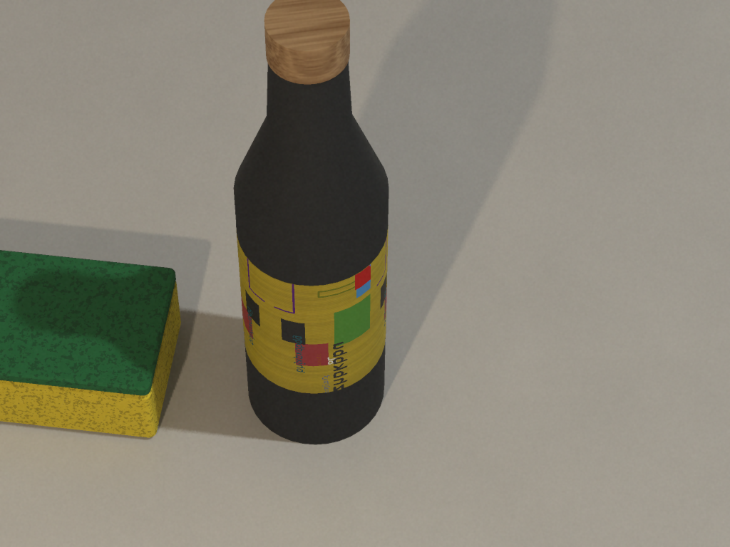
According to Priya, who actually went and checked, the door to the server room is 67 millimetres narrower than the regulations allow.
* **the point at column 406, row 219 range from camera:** 960 millimetres.
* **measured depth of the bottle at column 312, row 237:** 772 millimetres.
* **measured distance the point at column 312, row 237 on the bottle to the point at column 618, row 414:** 194 millimetres.
